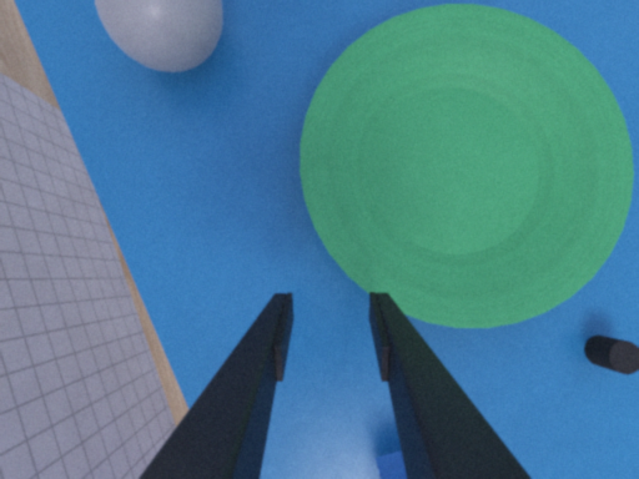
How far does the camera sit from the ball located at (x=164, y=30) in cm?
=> 16cm
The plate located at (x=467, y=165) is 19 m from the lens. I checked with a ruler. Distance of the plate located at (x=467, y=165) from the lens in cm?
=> 19 m can't be right. It looks like about 19cm.
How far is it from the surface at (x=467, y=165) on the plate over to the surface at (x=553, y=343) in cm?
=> 10cm
